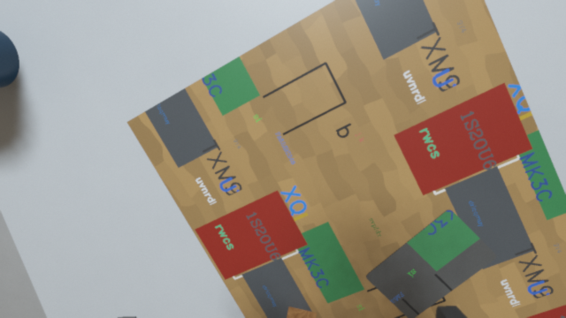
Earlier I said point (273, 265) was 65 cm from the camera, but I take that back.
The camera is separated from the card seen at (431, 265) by 29.8 cm.
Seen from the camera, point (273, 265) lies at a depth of 31.9 cm.
